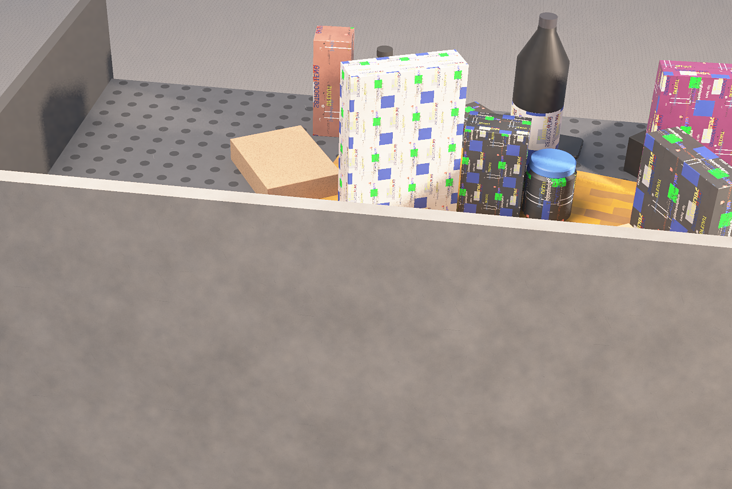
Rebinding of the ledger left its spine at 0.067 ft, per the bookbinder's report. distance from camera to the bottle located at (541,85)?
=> In camera coordinates, the bottle located at (541,85) has a depth of 6.5 ft.
